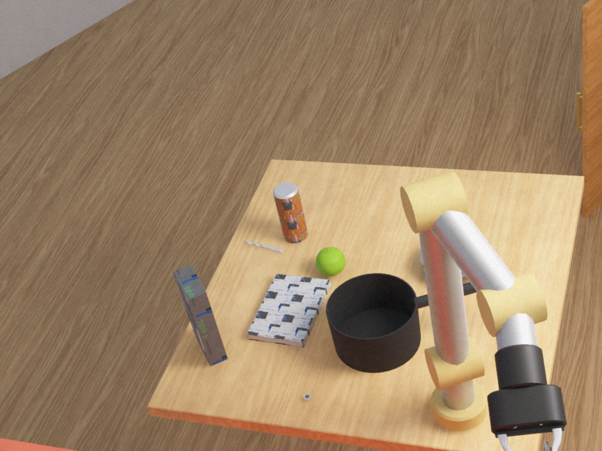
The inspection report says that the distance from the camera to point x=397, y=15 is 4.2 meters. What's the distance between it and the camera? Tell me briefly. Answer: Using the given value, 4.2 meters.
